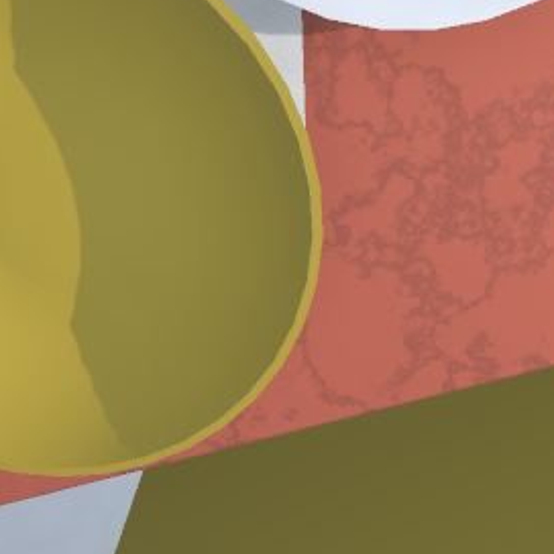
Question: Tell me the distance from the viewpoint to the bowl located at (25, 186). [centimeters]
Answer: 22.5cm

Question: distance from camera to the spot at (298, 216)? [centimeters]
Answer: 19.8cm

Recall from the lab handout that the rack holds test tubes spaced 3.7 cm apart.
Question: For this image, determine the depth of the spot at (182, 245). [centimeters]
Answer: 23.1cm

